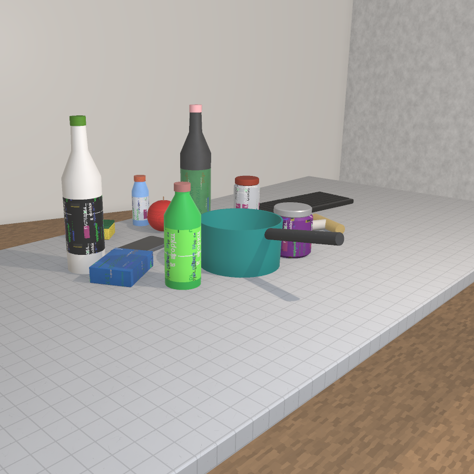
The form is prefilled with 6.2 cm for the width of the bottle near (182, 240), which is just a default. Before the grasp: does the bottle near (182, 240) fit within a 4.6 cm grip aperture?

No.

